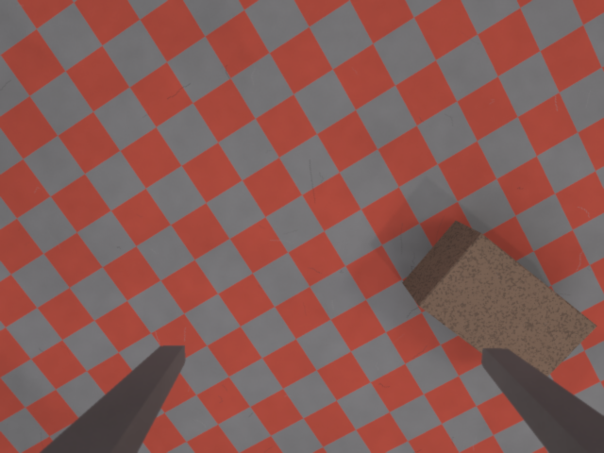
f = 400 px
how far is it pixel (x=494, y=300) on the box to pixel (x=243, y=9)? 24.4cm
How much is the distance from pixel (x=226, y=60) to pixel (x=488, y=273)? 21.6cm
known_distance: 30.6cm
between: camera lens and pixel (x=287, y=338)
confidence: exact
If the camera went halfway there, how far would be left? 15.3cm
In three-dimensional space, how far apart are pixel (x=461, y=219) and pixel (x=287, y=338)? 15.5cm
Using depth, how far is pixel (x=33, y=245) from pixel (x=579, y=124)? 39.2cm
